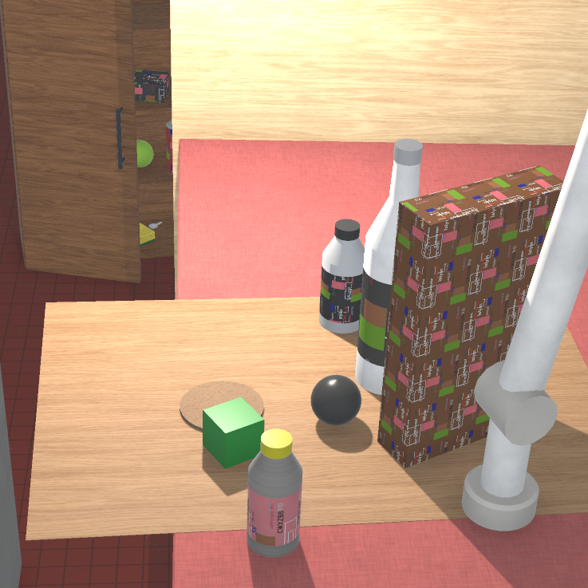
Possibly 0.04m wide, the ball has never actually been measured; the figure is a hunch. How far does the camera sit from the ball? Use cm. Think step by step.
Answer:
True size ≈ 5.5 cm
Endpoints: (310, 400), (361, 400)
Apparent size = 361 - 310 = 51 px
Focal length ≈ 1350 px
Depth = focal length × true size / apparent size = 1350 × 5.5 / 51 = 145.6 cm
